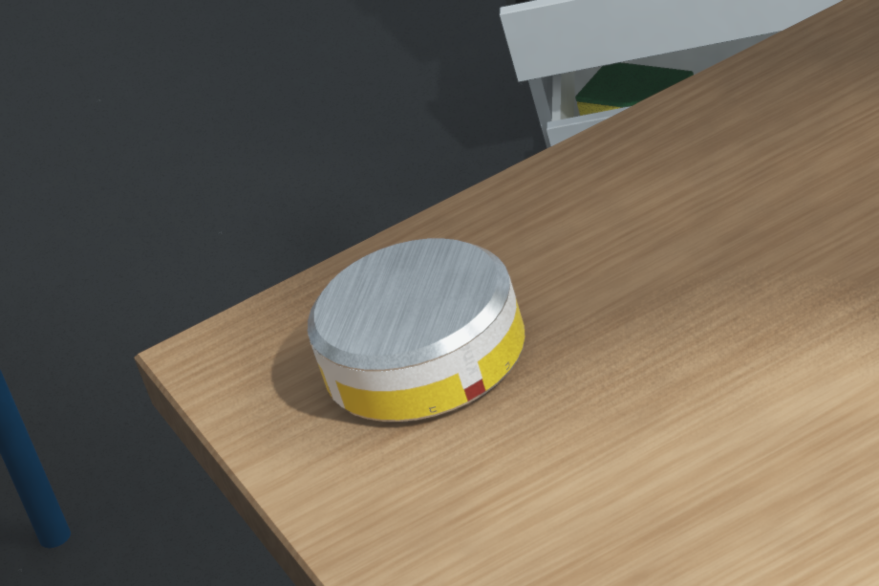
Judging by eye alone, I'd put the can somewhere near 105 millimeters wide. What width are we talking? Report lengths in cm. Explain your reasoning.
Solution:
Distance ≈ 119.4 cm
Edge pixels: (318, 363), (515, 297)
Apparent size = √((515 − 318)² + (363 − 297)²) = 208 px
Focal length ≈ 2970 px
Real size = distance × apparent size ÷ focal length = 119.4 × 208 ÷ 2970 = 8.4 cm
